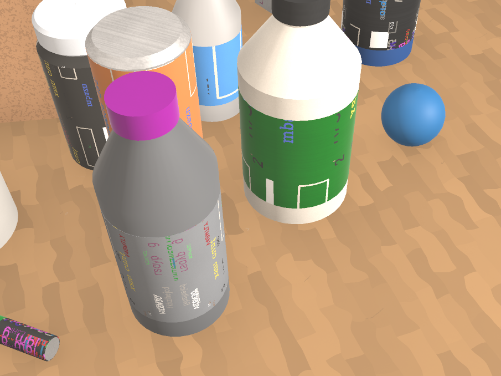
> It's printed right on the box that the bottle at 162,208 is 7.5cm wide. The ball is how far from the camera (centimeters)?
57.2cm.
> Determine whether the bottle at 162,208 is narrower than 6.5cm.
No.
